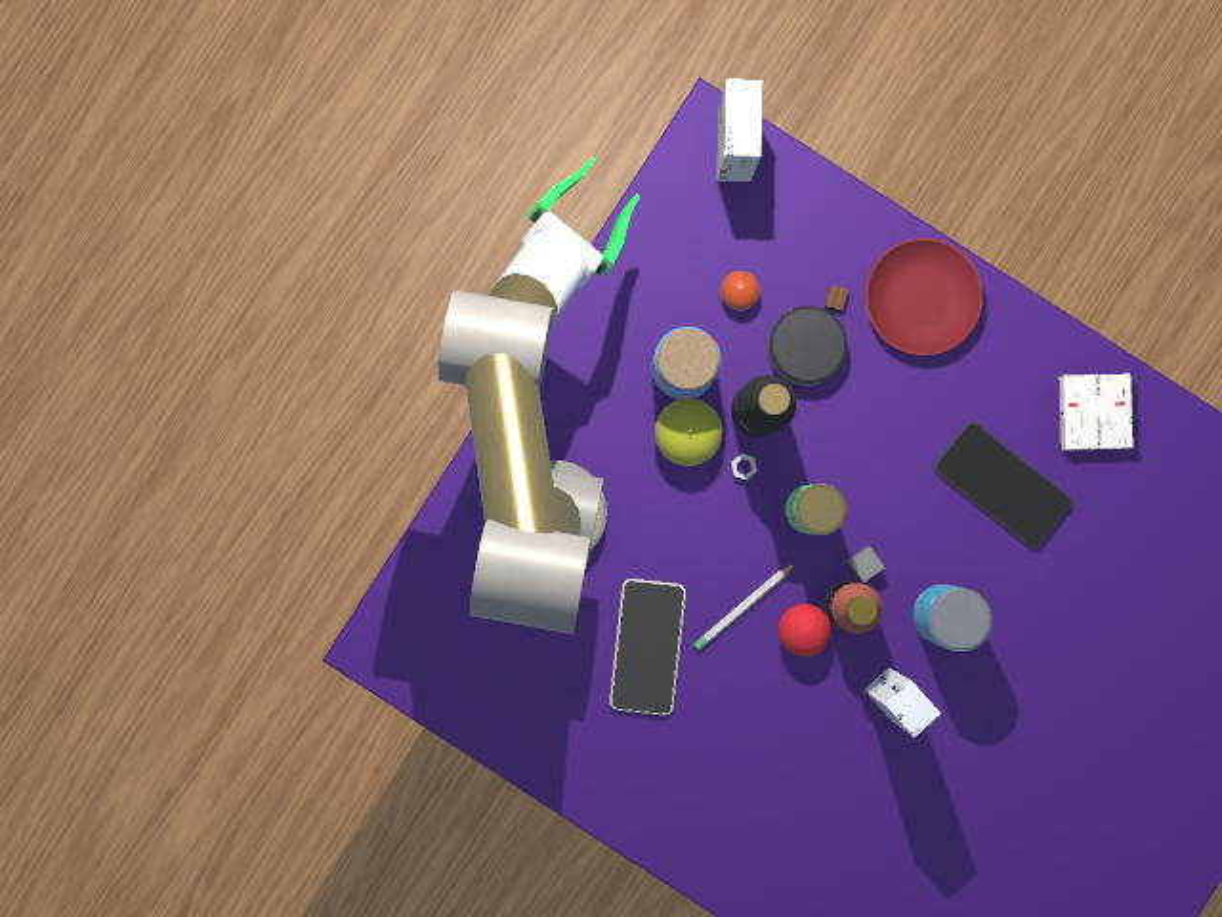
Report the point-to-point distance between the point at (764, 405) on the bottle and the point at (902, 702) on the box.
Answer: roughly 33 cm
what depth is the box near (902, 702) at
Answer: roughly 209 cm
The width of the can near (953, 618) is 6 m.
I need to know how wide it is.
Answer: About 6 cm, going by the photo. Is 6 m a typo?
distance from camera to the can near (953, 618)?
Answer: roughly 215 cm
